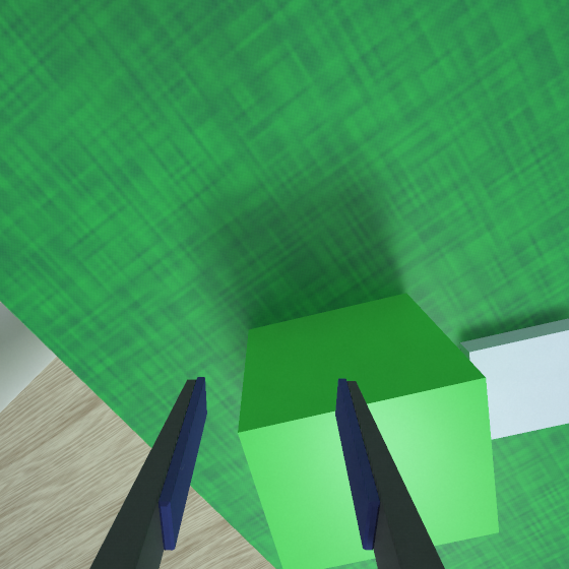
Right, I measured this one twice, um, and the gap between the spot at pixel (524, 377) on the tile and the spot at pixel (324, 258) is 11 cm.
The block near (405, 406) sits 12 cm from the camera.
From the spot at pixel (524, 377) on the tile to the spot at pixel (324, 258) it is 11 cm.
